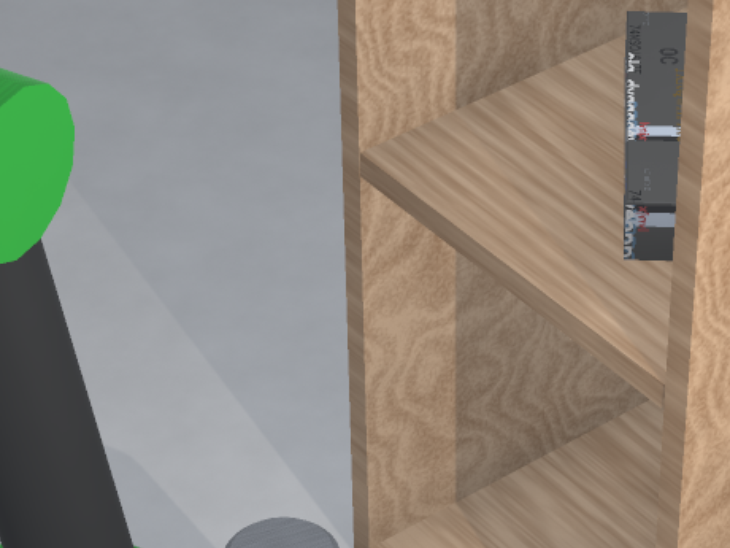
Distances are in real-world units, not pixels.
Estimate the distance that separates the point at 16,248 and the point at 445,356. 0.45 metres
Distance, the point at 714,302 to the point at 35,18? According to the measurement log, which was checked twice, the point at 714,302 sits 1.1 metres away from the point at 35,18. 1.1 metres
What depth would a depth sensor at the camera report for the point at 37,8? 2.49 metres
